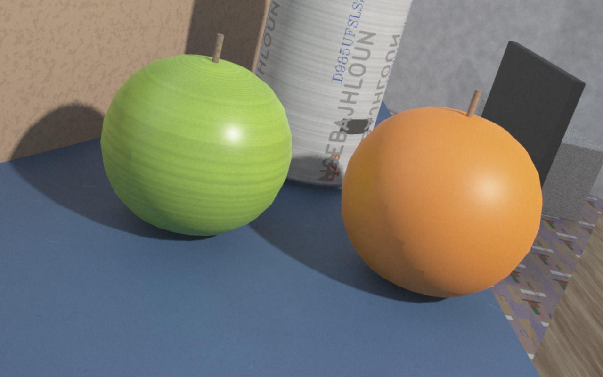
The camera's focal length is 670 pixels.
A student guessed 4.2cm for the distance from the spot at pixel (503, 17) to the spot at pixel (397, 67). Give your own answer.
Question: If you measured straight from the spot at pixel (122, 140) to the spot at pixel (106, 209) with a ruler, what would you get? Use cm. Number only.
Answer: 4.4

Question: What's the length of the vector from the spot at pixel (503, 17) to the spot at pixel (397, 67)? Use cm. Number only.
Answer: 69.8

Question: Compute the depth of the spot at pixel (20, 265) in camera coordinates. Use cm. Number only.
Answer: 21.6

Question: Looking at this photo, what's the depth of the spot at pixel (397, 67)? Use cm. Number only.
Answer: 411.7

